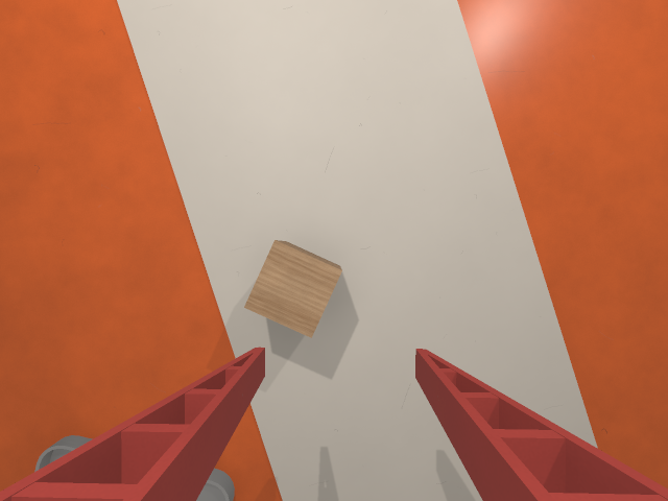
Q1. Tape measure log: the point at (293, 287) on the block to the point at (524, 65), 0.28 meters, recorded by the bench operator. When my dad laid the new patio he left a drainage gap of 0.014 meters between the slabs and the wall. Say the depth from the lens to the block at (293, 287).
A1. Approx. 0.201 meters.

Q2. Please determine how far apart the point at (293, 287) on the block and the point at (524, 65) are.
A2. 0.28 meters.

